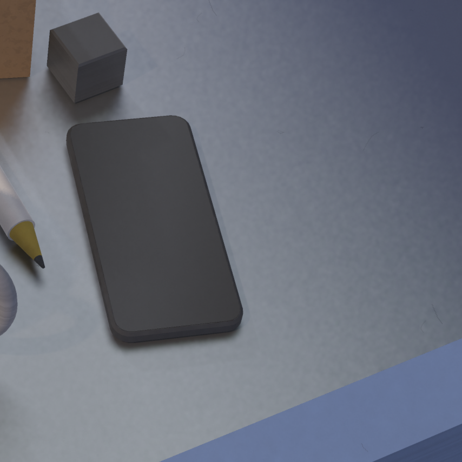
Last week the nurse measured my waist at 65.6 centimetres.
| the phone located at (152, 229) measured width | 7.1 centimetres |
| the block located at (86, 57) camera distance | 109.6 centimetres |
